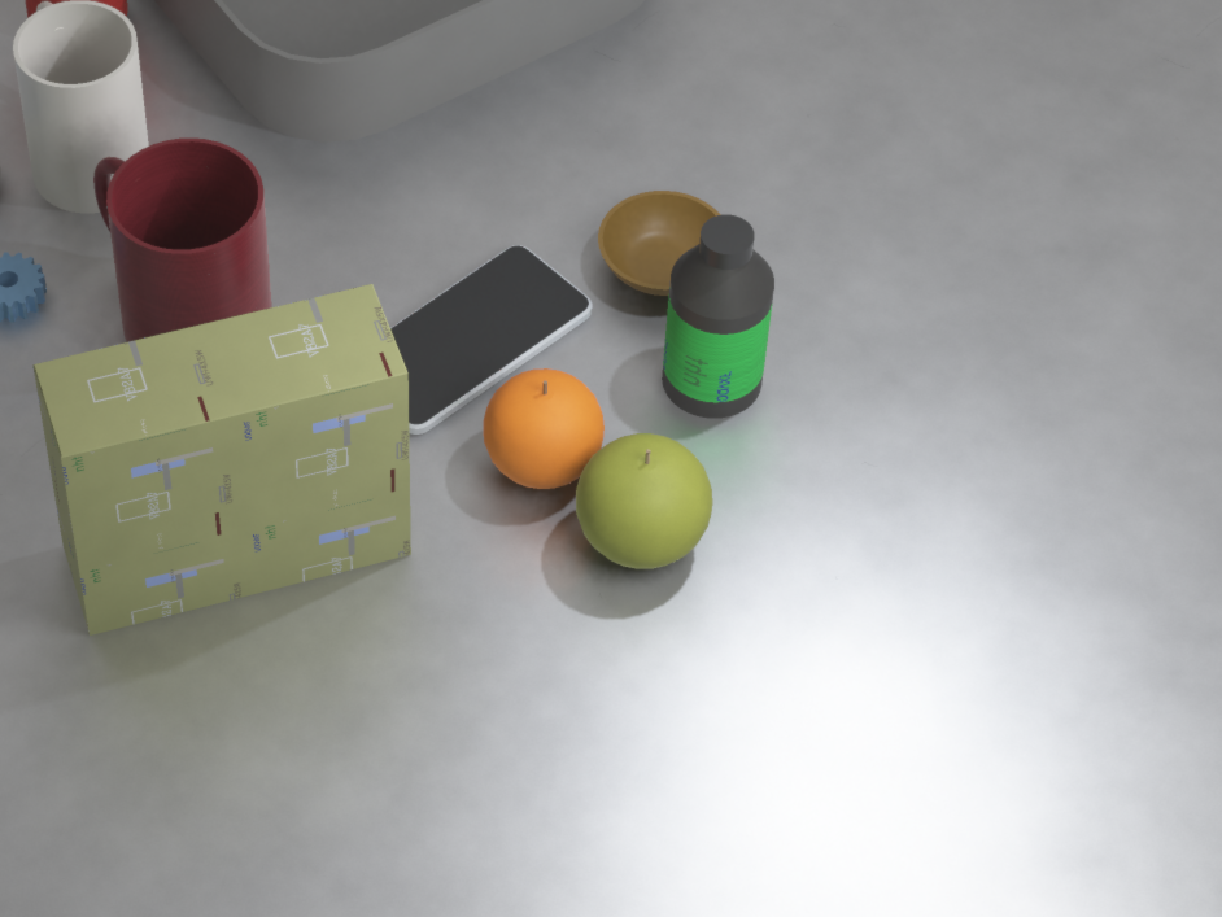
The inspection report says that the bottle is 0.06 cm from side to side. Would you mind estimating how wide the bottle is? About 0.06 m, going by the photo. Is 0.06 cm a typo?
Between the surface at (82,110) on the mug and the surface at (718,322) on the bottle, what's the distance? Roughly 0.41 m
